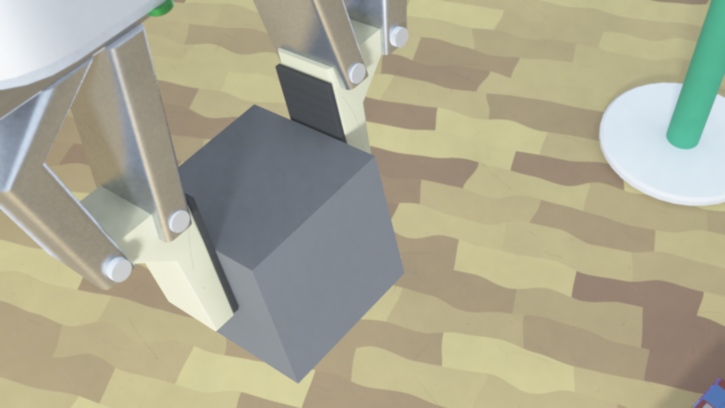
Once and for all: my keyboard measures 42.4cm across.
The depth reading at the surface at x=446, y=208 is 67.7cm.
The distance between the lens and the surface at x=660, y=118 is 71.9cm.
